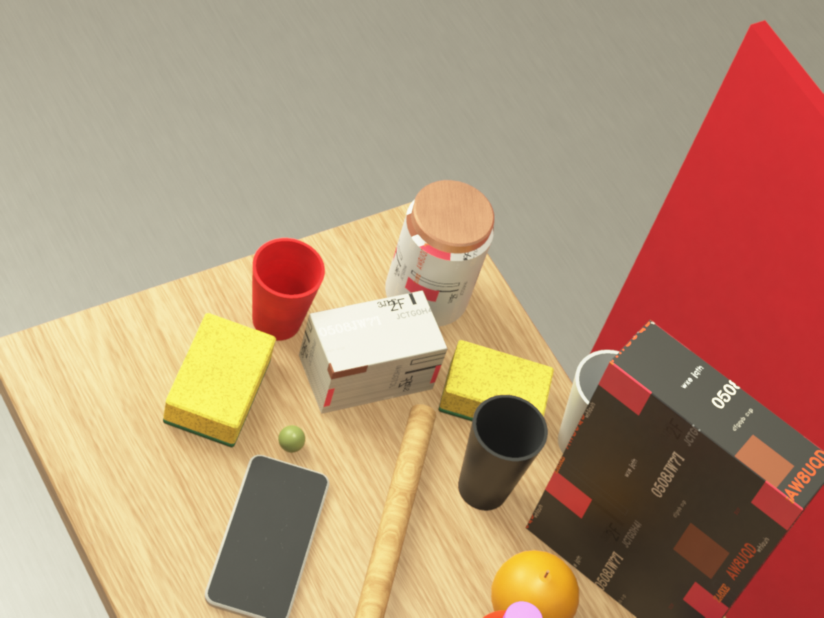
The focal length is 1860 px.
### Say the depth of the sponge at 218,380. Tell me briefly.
Roughly 1.69 m.

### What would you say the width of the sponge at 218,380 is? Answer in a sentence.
It measures about 0.07 m.

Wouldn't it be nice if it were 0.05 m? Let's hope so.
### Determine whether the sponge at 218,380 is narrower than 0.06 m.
No

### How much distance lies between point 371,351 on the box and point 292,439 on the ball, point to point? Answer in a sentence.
My estimate is 0.11 m.

